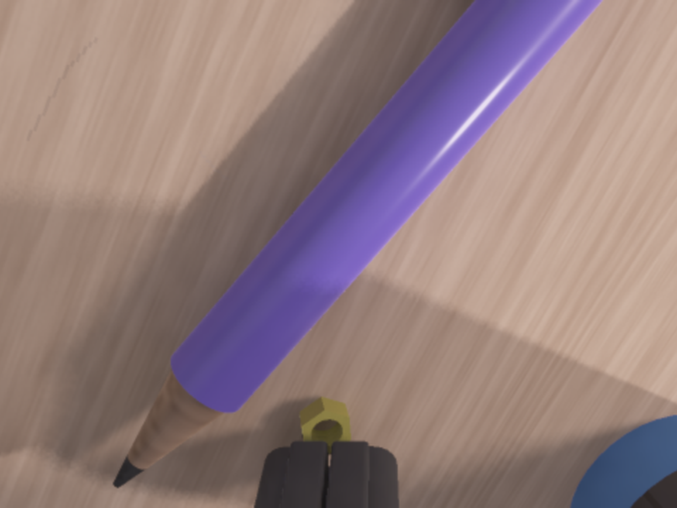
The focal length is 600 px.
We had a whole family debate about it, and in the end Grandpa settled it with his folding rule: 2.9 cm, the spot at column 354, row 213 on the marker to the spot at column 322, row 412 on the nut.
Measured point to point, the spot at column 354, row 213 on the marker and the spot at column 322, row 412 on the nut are 2.9 cm apart.
